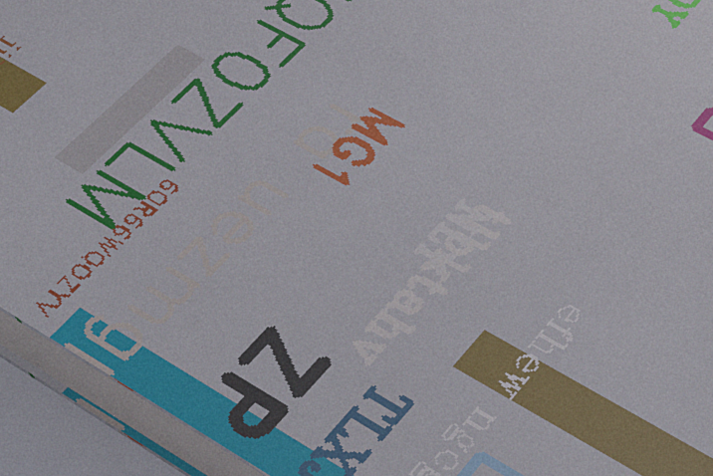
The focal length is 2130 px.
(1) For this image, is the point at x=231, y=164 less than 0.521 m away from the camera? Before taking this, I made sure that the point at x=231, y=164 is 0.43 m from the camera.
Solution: yes
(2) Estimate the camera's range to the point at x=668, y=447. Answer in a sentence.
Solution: The range from the camera to the point at x=668, y=447 is 0.385 m.
